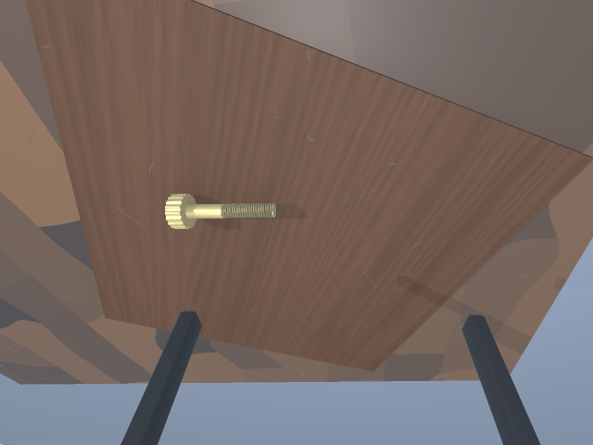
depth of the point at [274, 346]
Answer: Approx. 28.4 cm
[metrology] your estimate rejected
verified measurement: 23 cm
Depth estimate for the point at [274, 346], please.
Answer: 23 cm
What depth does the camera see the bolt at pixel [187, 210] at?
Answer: Approx. 13.8 cm
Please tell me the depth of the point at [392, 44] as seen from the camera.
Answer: Approx. 9.5 cm
